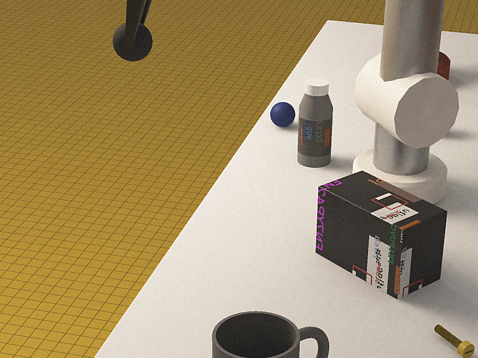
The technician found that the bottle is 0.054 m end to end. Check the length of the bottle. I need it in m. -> 0.054 m.
